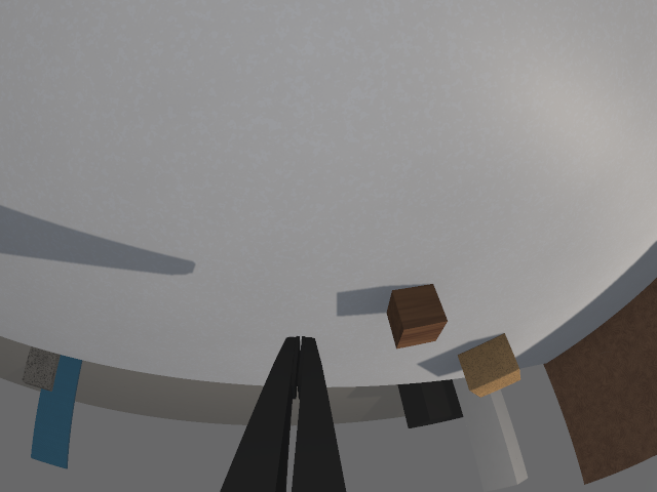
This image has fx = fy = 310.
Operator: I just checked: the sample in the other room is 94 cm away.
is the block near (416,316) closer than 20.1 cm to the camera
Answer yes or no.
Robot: Yes.
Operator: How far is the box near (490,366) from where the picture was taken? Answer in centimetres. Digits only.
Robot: 27.6
